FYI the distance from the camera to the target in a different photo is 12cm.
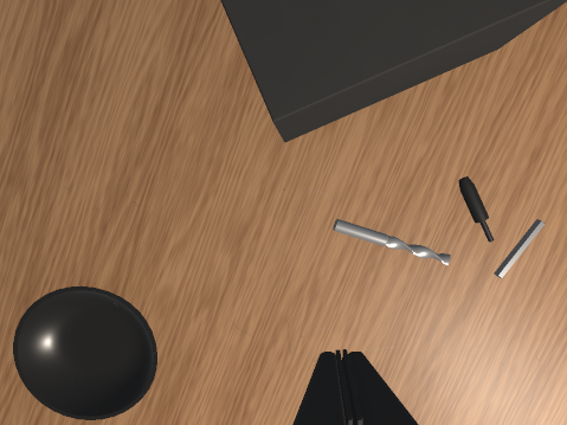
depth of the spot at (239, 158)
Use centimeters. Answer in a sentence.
The range from the camera to the spot at (239, 158) is 25.8cm.

